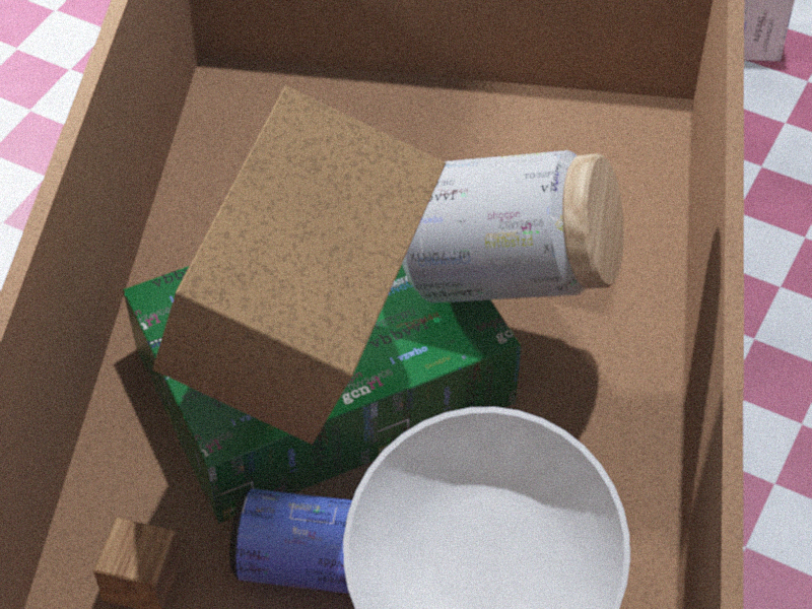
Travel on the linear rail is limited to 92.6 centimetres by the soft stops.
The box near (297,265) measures 9.6 centimetres across.
